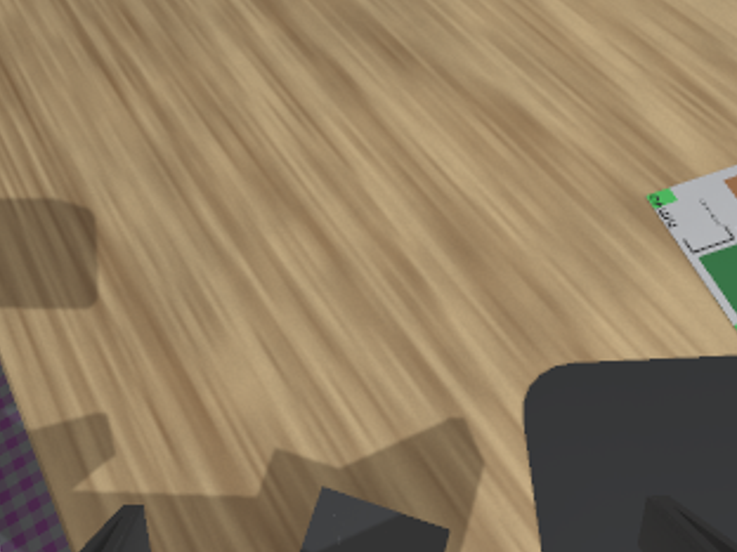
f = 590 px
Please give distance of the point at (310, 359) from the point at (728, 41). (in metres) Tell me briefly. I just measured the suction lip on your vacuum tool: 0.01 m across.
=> Approximately 0.167 m.
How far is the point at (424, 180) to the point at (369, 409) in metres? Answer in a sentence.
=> They're about 0.075 m apart.
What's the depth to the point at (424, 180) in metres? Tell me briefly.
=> 0.189 m.
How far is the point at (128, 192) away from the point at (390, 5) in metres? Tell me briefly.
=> roughly 0.116 m
